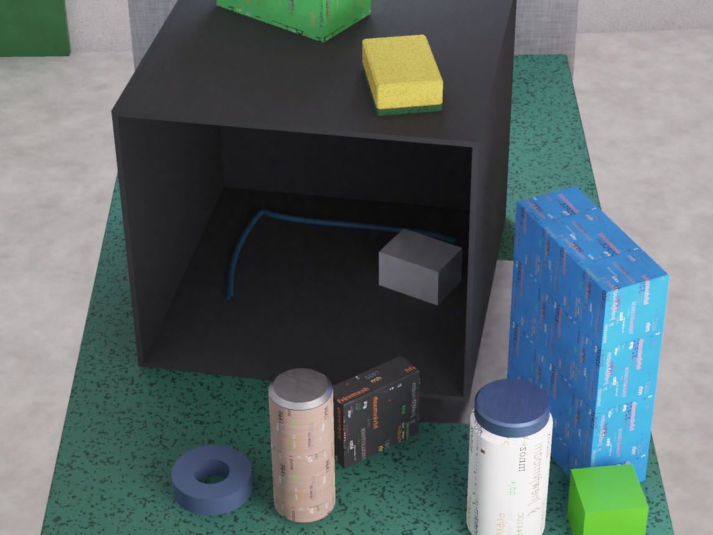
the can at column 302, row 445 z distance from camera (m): 1.4
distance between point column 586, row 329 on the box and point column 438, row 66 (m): 0.3
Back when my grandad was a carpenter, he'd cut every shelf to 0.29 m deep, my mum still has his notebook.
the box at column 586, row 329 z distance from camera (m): 1.4
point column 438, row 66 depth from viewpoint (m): 1.5
